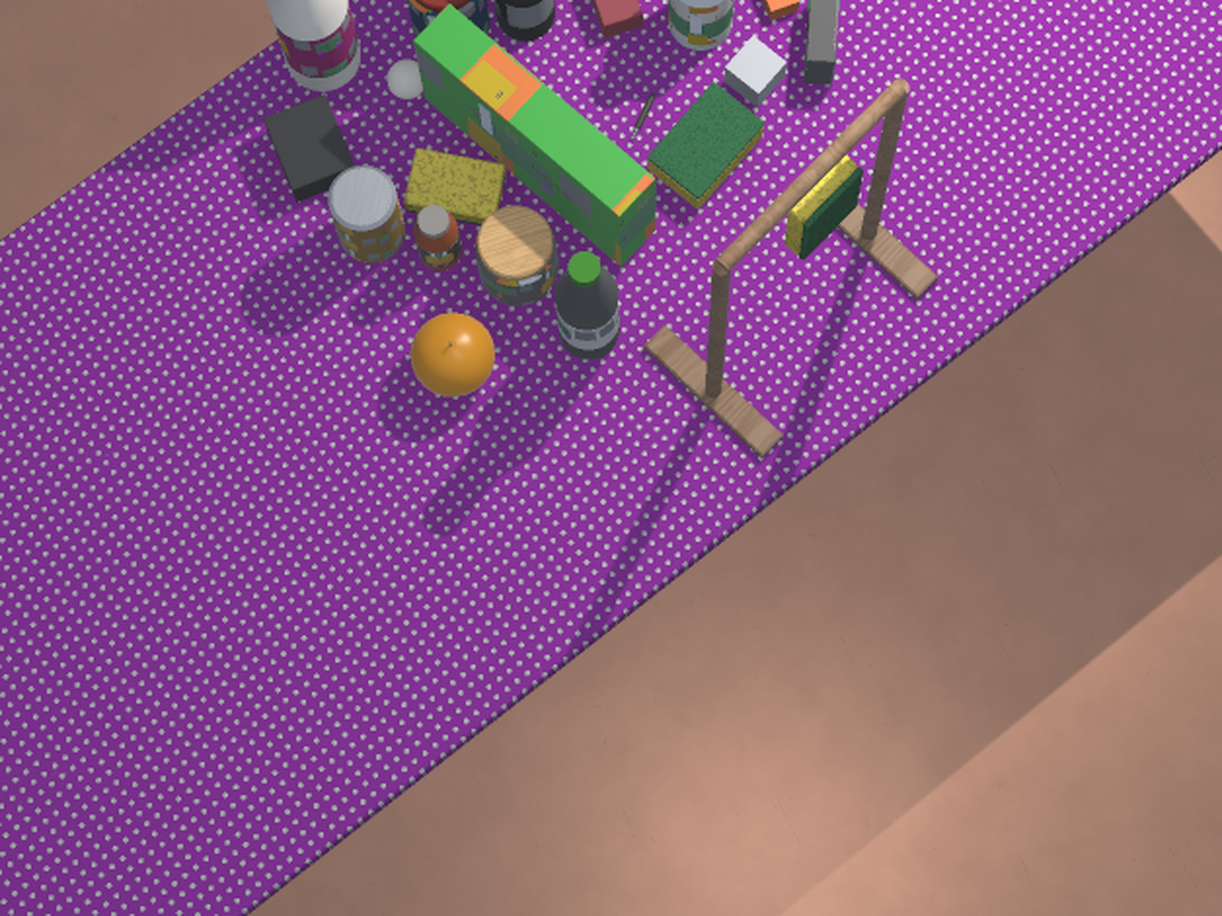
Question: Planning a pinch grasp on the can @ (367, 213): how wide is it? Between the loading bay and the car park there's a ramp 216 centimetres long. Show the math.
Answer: Depth ~ 318.1 cm
Edges: (334, 223), (397, 205)
Size in the image = sqrt((397 - 334)**2 + (223 - 205)**2) = 66 px
Focal length ~ 3320 px
Physical size = depth * size in the image / focal length = 318.1 * 66 / 3320 = 6.3 cm
